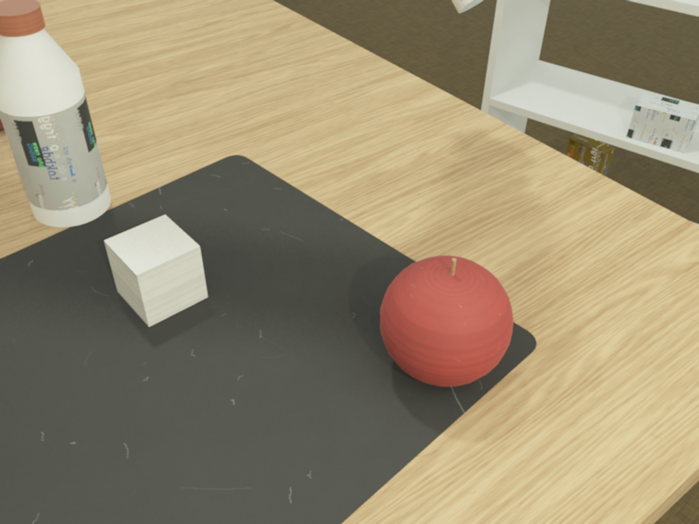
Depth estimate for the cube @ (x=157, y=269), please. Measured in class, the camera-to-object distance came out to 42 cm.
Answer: 42 cm
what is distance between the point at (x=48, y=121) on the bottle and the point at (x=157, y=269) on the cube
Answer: 13.4 cm
